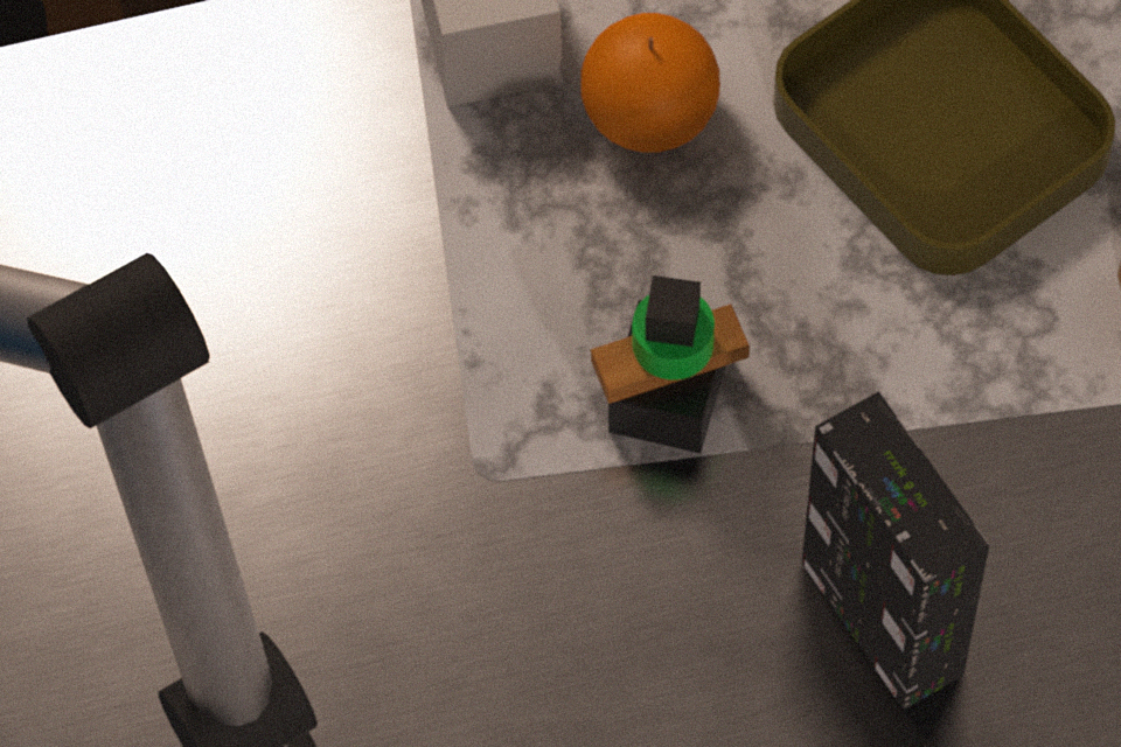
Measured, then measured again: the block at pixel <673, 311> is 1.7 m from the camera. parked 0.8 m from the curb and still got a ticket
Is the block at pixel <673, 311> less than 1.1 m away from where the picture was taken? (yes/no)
no
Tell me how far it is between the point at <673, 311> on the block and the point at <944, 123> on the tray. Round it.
around 0.2 m
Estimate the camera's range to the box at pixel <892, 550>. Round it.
around 1.6 m
